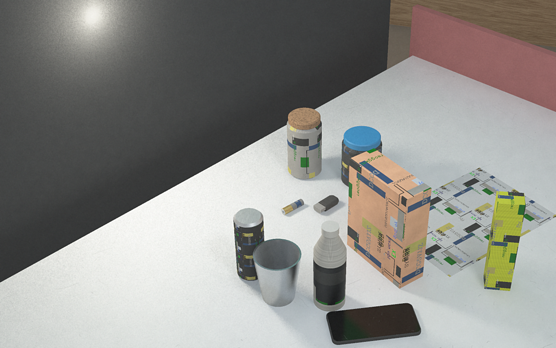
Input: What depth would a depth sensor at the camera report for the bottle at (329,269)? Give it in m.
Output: approximately 1.39 m
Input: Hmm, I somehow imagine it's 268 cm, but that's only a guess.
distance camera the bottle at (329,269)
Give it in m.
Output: approximately 1.39 m
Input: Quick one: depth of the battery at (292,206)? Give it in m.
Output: approximately 1.67 m
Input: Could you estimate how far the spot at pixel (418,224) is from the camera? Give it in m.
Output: approximately 1.43 m
